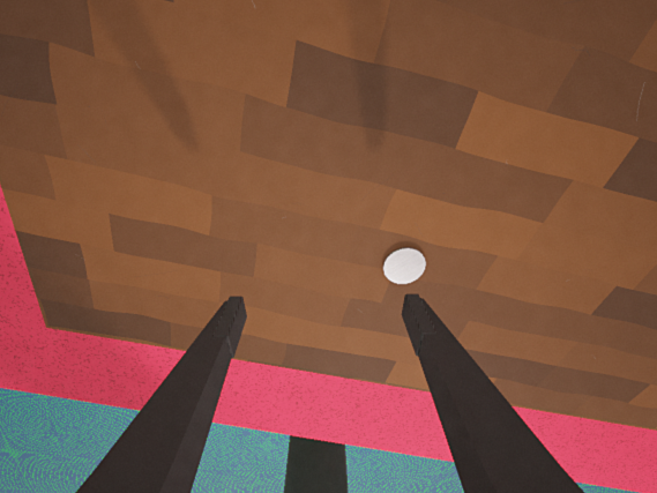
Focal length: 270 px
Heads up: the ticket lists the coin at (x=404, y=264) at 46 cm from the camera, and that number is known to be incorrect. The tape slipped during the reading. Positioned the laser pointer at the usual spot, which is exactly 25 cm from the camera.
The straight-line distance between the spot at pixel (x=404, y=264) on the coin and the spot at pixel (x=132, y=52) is 15 cm.
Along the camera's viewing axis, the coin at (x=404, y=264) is 15 cm out.
